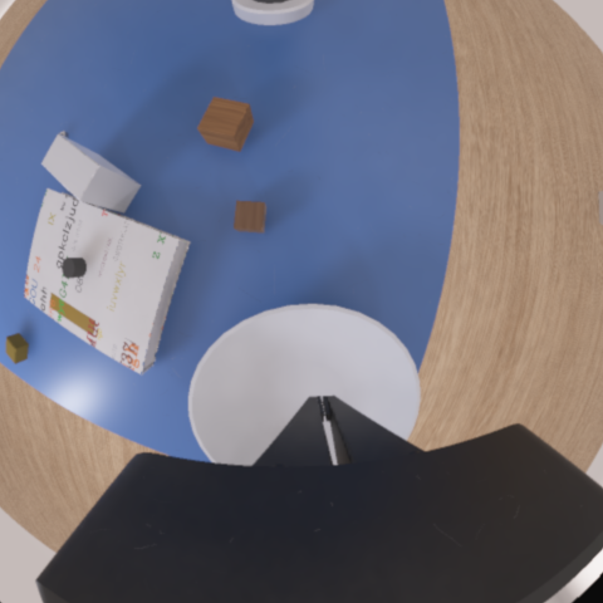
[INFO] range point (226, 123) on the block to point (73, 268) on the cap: 16.6 cm.
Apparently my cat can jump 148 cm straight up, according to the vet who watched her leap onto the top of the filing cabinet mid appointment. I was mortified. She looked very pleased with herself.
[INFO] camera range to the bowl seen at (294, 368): 21.5 cm.
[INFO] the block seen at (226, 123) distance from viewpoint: 15.7 cm.
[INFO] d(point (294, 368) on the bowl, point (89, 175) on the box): 21.7 cm.
